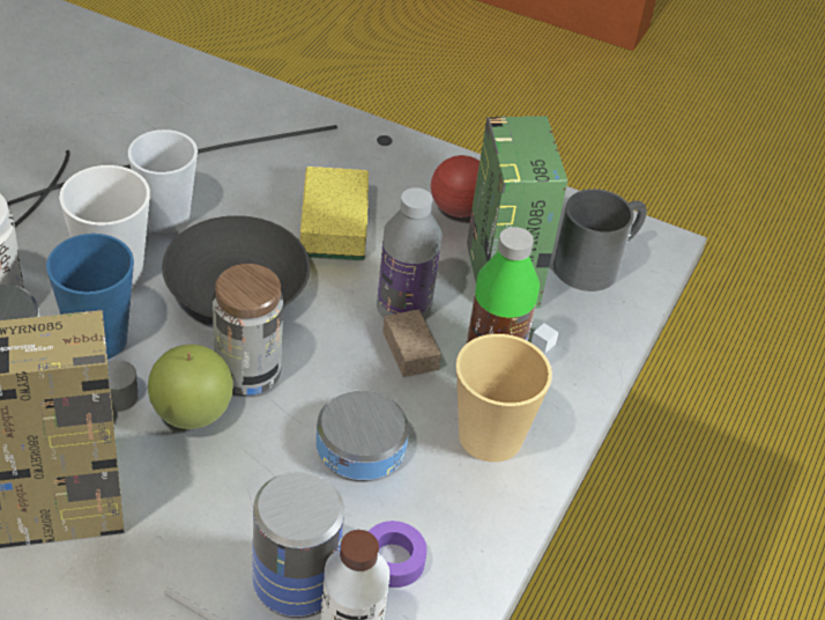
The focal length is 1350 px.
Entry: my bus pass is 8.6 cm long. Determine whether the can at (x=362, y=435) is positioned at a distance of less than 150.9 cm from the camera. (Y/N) Y
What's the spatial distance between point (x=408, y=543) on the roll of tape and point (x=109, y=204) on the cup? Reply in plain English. Around 47.8 cm.
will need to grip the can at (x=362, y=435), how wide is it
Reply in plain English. 8.2 cm, roughly.
